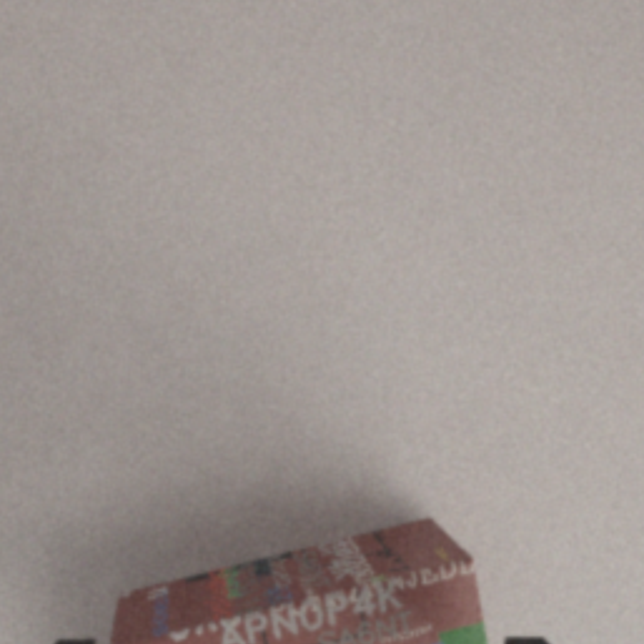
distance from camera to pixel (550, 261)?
It's roughly 18.6 cm from the lens.

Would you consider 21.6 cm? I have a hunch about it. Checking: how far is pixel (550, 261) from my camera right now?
About 18.6 cm from the camera.

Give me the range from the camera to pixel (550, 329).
The depth is 18.7 cm.

